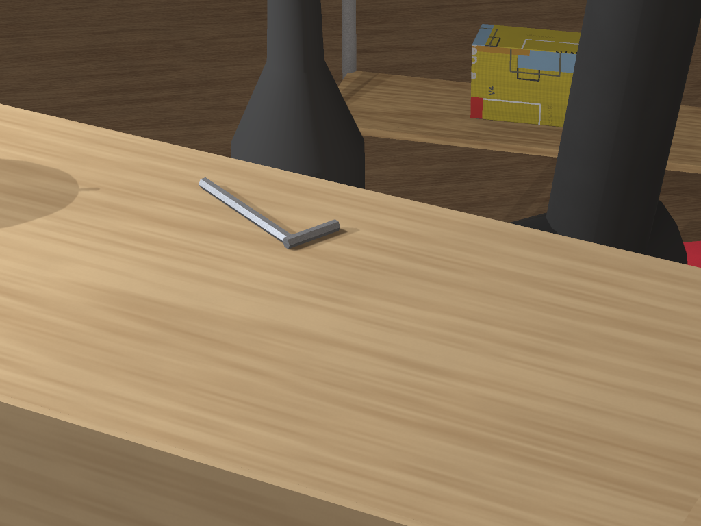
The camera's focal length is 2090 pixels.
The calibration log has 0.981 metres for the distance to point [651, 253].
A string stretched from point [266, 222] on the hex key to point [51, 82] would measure 2.335 metres.
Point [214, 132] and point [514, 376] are 2.242 metres apart.
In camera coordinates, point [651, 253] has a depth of 0.981 metres.
